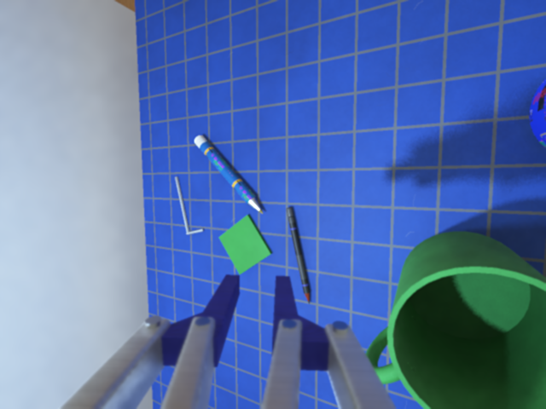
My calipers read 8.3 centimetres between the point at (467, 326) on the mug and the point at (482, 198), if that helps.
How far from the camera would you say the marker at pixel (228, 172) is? Approximately 25.5 centimetres.
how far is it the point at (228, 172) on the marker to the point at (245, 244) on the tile Approximately 6.8 centimetres.
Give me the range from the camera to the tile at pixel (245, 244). Approximately 25.9 centimetres.
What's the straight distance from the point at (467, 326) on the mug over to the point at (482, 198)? 8.3 centimetres.
